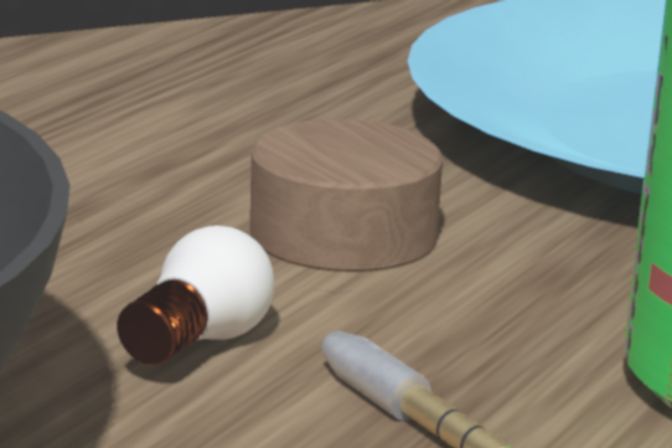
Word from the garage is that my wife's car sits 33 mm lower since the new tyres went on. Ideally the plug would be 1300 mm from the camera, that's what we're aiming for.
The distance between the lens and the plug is 369 mm.
